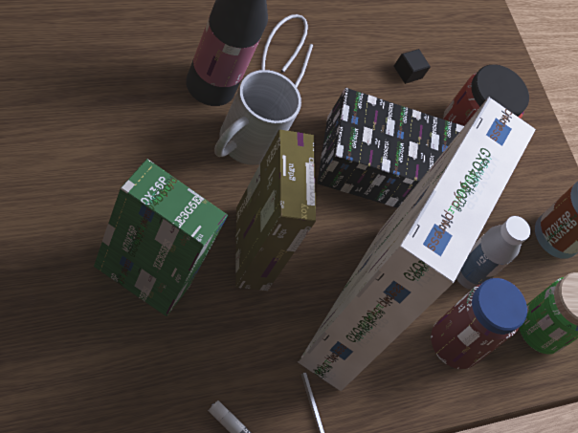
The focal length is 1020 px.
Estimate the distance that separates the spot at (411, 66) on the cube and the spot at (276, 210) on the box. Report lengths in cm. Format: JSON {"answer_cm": 40.1}
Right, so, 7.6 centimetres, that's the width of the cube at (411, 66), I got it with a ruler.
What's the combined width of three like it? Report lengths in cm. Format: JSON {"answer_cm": 22.8}
